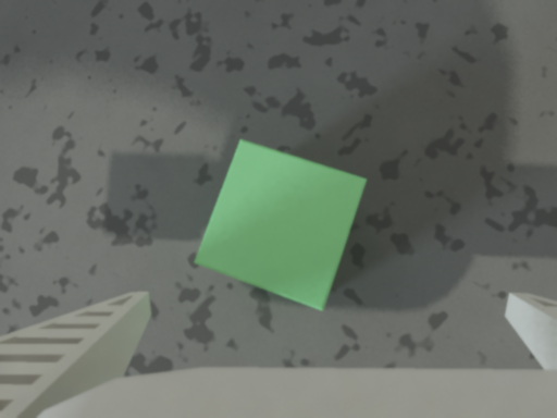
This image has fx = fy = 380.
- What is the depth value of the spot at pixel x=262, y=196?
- roughly 0.092 meters
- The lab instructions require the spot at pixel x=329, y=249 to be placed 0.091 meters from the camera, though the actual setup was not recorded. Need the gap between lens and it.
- roughly 0.089 meters
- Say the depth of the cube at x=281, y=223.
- roughly 0.091 meters
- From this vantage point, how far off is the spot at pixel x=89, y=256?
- roughly 0.128 meters
